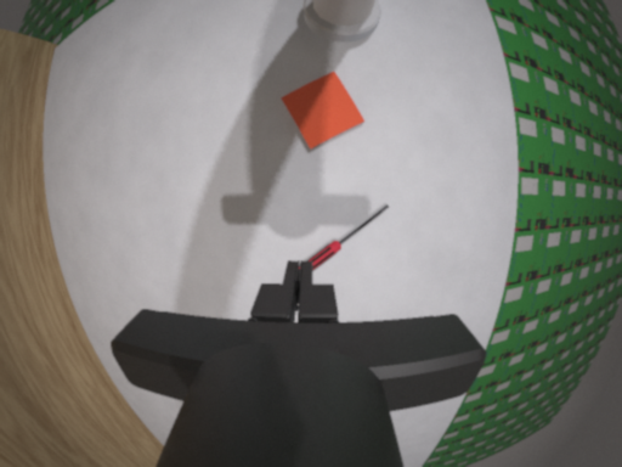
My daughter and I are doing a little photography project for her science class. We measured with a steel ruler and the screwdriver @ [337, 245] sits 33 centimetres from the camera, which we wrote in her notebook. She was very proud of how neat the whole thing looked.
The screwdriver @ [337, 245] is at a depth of 33 centimetres.
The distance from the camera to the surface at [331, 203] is 33 centimetres.
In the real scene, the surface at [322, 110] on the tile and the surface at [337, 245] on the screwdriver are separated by 18 centimetres, point to point.
